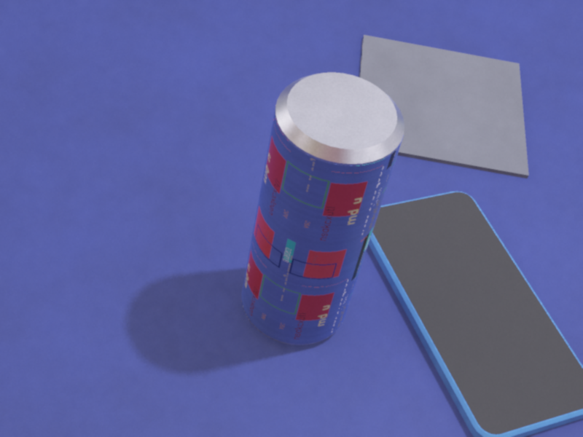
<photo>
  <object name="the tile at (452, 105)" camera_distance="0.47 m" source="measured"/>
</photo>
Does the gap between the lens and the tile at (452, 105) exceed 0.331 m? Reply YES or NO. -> YES
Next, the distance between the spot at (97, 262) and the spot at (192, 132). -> 0.085 m
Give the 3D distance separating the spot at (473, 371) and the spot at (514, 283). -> 0.05 m
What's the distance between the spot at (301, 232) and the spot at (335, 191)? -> 0.024 m
